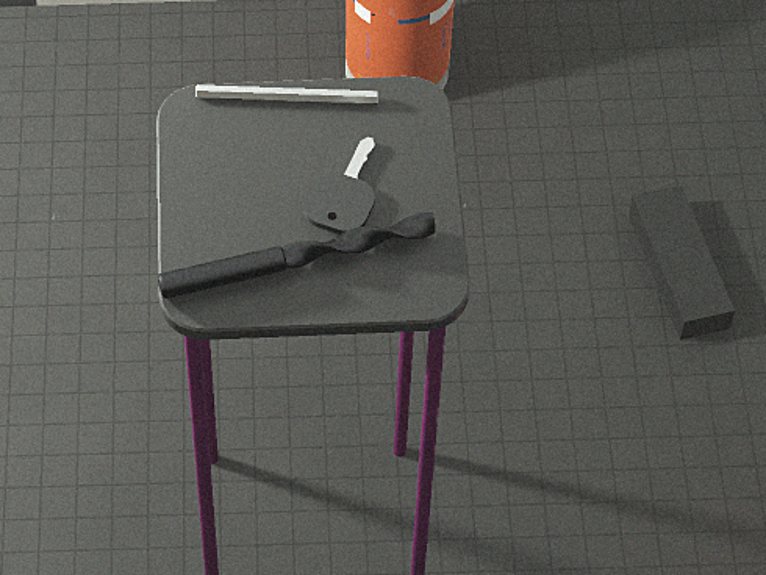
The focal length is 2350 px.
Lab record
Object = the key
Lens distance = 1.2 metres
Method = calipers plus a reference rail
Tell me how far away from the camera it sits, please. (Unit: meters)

1.2 metres

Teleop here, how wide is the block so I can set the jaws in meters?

about 0.04 metres

